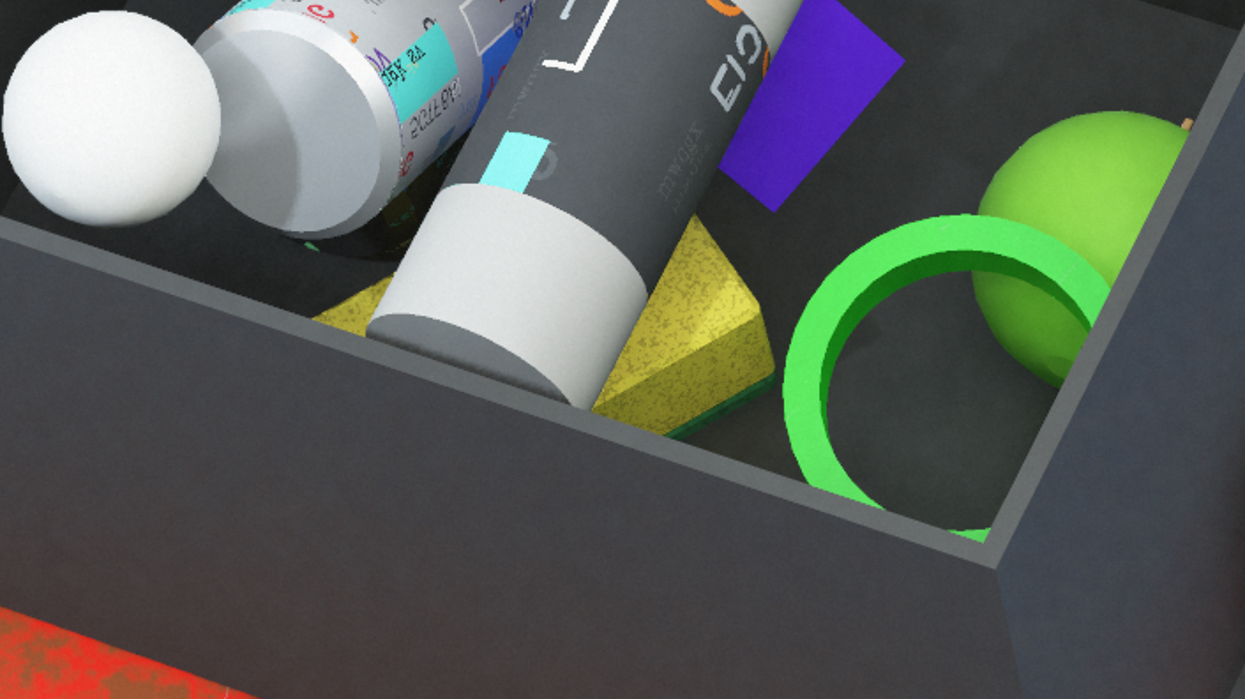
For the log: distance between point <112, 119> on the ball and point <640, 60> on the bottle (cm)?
14 cm
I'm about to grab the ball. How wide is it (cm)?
6 cm
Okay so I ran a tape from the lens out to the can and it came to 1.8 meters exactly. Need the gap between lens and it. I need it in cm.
180 cm
